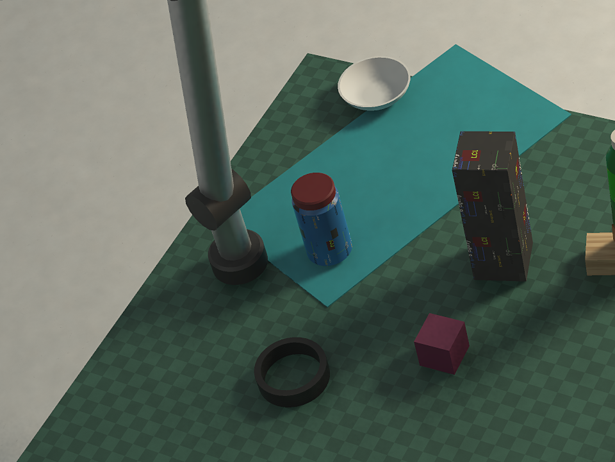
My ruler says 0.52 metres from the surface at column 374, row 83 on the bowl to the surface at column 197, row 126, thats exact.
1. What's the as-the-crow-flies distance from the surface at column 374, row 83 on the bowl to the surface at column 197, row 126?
0.52 metres
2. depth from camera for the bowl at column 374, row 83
2.77 metres
